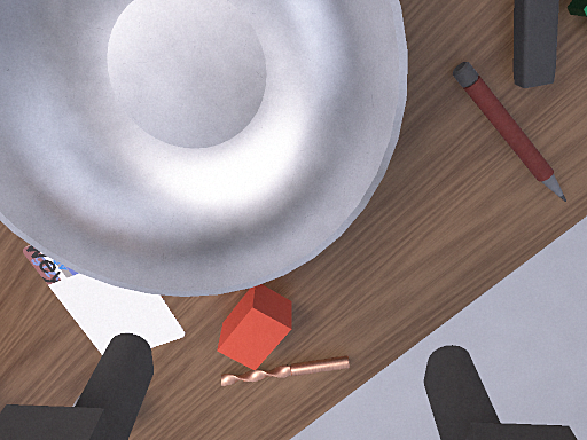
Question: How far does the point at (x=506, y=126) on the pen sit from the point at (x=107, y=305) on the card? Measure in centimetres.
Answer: 23 cm

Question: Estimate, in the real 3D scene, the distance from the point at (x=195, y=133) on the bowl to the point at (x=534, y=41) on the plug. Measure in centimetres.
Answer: About 15 cm, straight-line.

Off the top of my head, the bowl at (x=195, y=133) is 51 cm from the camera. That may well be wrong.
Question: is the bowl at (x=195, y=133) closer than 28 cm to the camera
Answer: Yes

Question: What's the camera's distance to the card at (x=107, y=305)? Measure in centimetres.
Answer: About 27 cm from the camera.

